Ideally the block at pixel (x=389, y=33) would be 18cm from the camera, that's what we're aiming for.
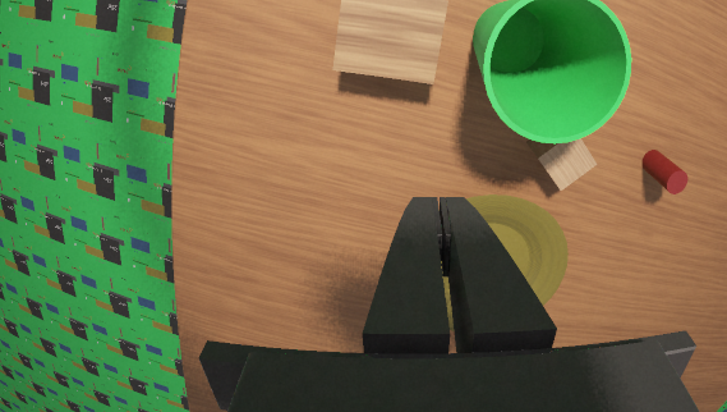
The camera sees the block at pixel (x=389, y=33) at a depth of 25.4cm.
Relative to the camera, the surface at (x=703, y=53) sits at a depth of 26.7cm.
